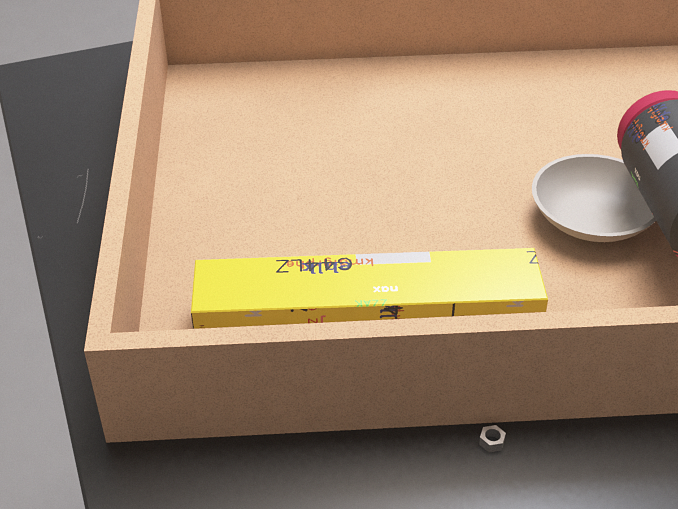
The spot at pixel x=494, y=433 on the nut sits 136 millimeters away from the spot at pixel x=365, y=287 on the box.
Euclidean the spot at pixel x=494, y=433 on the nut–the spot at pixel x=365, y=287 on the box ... 136 millimeters.
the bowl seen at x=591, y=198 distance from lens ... 909 millimeters.
